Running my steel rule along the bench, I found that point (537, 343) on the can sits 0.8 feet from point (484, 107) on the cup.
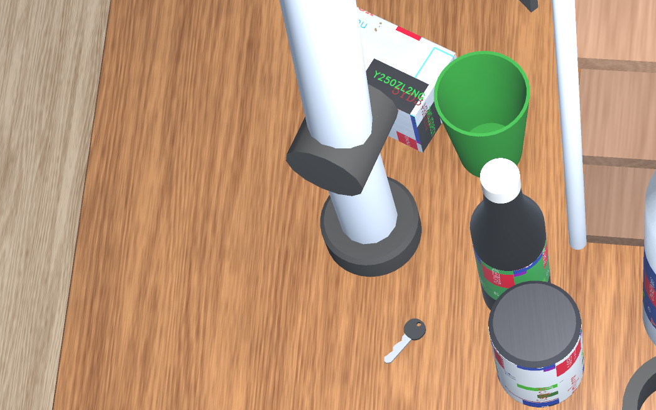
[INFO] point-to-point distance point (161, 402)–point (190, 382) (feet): 0.1
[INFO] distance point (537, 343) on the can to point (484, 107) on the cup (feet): 0.8
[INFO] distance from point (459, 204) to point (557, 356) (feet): 0.7
